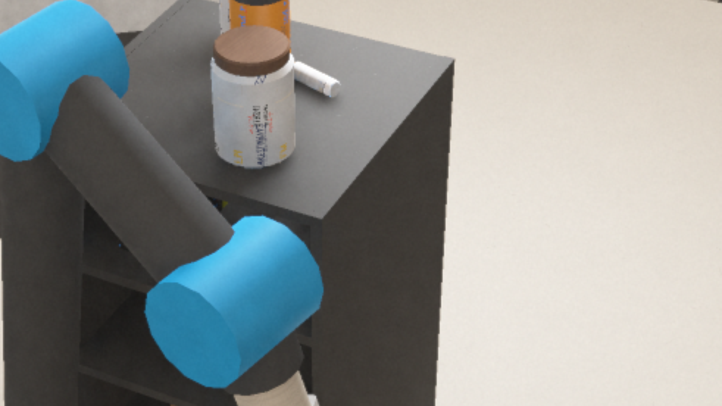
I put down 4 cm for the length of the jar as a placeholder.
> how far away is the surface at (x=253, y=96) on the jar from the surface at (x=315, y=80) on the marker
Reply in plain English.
About 17 cm apart.
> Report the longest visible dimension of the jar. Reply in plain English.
About 13 cm.
